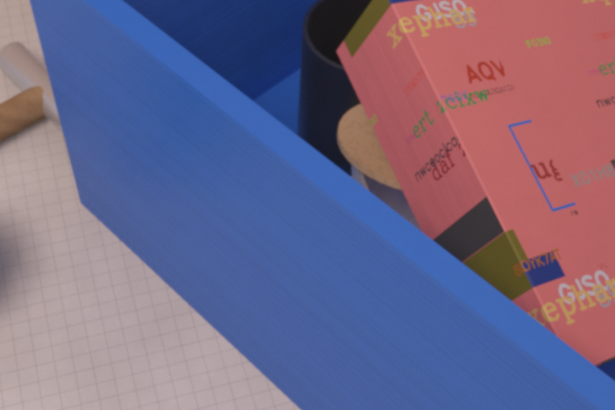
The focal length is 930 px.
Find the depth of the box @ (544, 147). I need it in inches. Approximately 17.8 inches
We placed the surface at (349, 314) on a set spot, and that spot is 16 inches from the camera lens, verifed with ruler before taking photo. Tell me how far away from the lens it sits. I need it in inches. 16 inches
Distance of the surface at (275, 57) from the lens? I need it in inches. Approximately 25.5 inches
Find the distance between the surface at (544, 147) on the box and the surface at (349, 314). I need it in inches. Approximately 4.4 inches
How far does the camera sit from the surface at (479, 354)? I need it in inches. Approximately 13.6 inches
